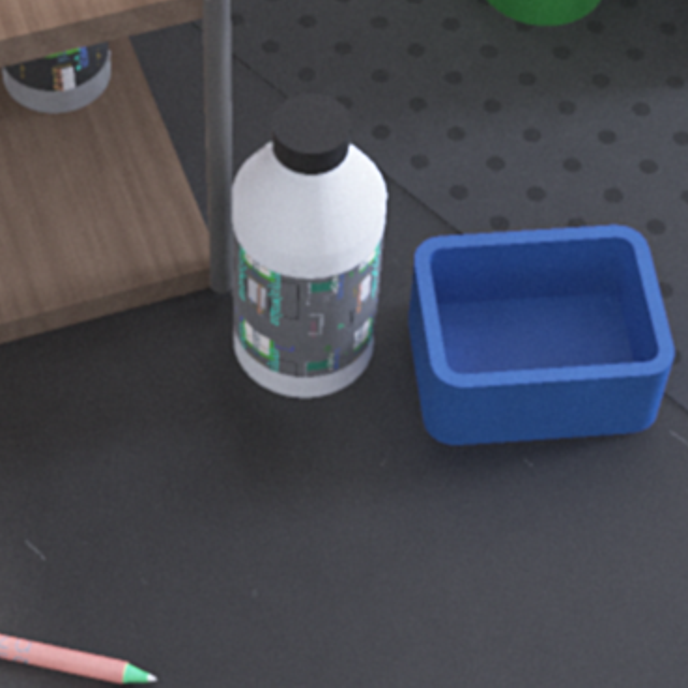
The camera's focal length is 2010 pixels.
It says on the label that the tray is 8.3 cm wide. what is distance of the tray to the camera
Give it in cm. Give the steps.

Physical span = 8.3 cm (your figure)
Opposite edges: (411, 343), (669, 325)
Apparent span = sqrt((669 - 411)^2 + (343 - 325)^2) = 259 px
Distance from the camera = focal length * physical span / apparent span = 2010 * 8.3 / 259 = 64.4 cm
